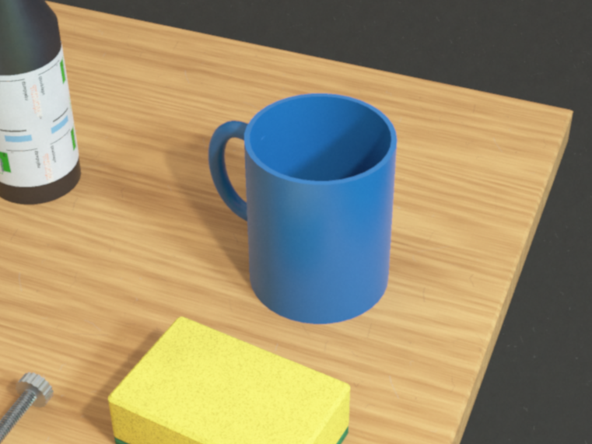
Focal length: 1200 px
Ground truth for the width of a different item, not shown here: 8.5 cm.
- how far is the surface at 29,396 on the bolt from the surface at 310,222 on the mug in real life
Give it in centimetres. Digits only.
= 17.3
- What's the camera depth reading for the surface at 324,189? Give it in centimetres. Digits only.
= 62.2
